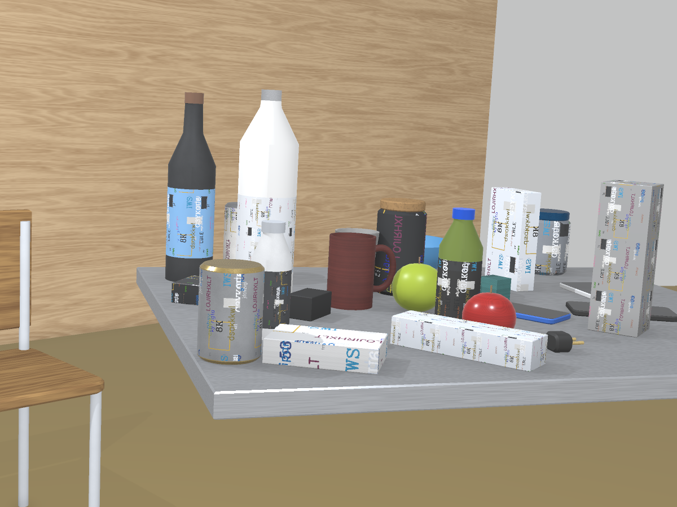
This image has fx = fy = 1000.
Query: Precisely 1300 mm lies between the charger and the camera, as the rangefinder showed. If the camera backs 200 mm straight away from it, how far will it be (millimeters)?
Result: 1500 mm
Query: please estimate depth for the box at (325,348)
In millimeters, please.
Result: 1163 mm
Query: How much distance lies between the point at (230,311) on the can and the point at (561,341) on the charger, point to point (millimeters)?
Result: 442 mm
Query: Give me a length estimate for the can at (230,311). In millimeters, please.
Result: 123 mm
